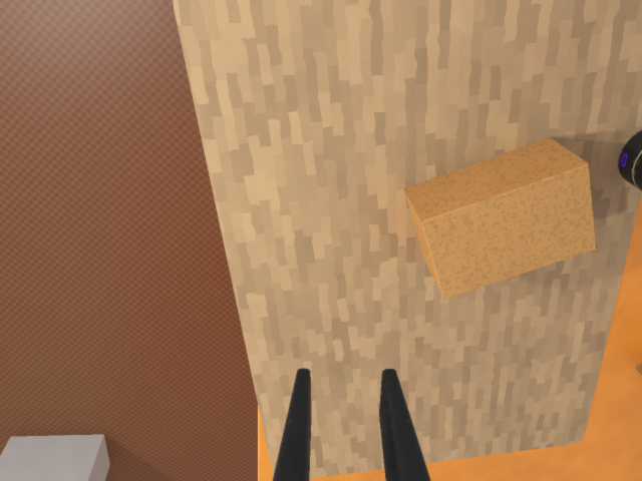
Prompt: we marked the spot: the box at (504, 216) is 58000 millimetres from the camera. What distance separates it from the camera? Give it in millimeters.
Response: That 58000 millimetres doesn't fit this picture. I'd estimate 394 millimetres.

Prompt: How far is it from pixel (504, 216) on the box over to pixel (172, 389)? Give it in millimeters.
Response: 1391 millimetres.

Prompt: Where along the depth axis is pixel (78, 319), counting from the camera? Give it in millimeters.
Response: 1414 millimetres.

